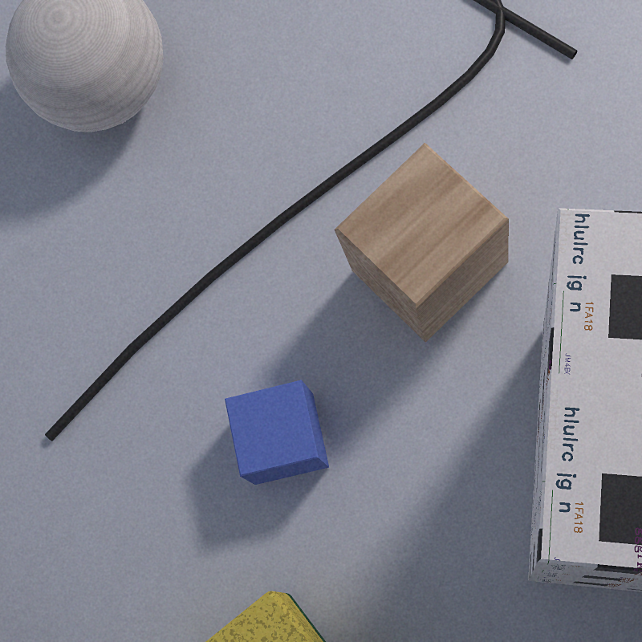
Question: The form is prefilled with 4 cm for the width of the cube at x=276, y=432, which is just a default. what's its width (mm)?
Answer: 34 mm.

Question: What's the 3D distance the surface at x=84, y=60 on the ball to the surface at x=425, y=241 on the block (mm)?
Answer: 158 mm.

